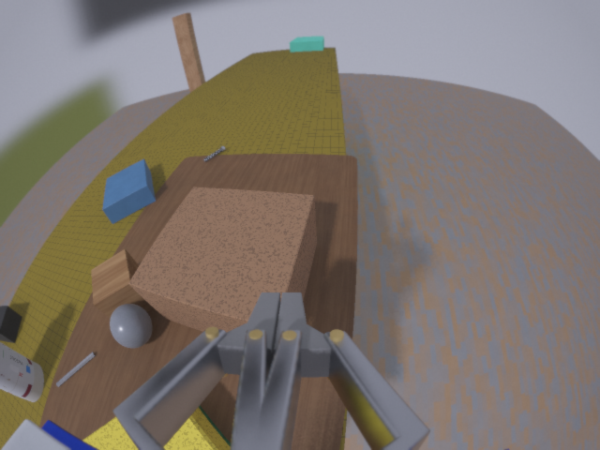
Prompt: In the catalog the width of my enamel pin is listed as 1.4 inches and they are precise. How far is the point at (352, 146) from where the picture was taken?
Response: 77 inches.

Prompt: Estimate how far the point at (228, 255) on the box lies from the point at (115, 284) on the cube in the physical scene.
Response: 5 inches.

